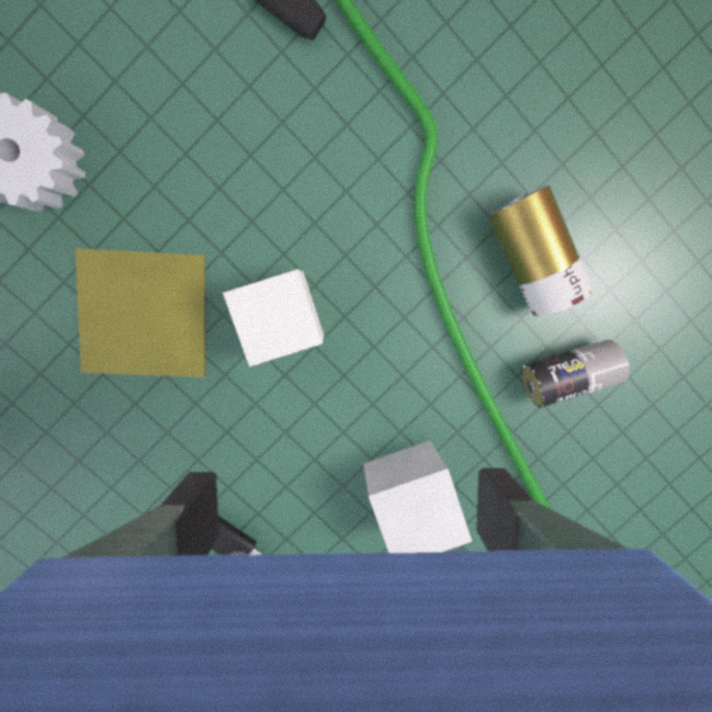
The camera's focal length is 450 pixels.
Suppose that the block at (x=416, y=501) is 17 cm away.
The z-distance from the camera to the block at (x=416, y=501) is 17 cm.
